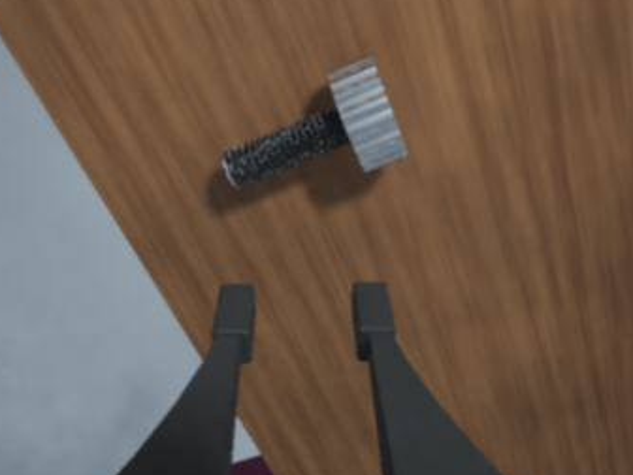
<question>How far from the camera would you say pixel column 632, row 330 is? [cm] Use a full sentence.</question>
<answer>The camera is separated from pixel column 632, row 330 by 29.4 centimeters.</answer>
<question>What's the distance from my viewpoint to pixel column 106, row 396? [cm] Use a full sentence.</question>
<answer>The z-distance from the camera to pixel column 106, row 396 is 31 centimeters.</answer>
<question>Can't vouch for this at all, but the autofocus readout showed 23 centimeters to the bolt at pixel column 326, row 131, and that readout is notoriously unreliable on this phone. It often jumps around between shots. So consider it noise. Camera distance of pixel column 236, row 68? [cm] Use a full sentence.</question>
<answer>The distance between the lens and pixel column 236, row 68 is 22.4 centimeters.</answer>
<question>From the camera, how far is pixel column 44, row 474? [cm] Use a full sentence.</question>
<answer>The distance between the lens and pixel column 44, row 474 is 33.9 centimeters.</answer>
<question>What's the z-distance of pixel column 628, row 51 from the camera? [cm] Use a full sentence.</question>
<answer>The camera sees pixel column 628, row 51 at a depth of 22.4 centimeters.</answer>
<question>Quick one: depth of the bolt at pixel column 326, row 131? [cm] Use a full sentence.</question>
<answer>The bolt at pixel column 326, row 131 sits 21 centimeters from the camera.</answer>
